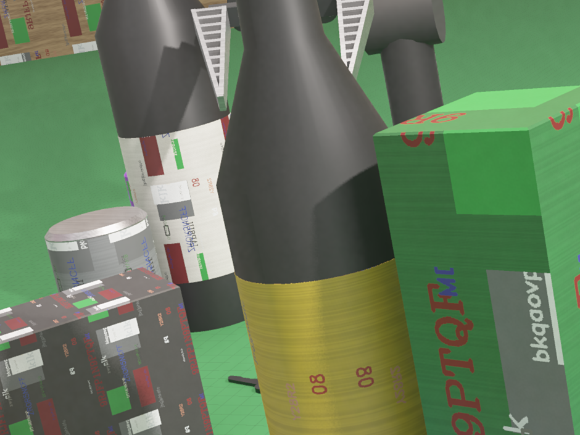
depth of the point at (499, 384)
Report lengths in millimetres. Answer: About 403 mm
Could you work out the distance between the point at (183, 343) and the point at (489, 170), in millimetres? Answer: About 326 mm
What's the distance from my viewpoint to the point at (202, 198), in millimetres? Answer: About 876 mm
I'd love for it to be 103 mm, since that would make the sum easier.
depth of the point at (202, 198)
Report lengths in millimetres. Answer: About 876 mm
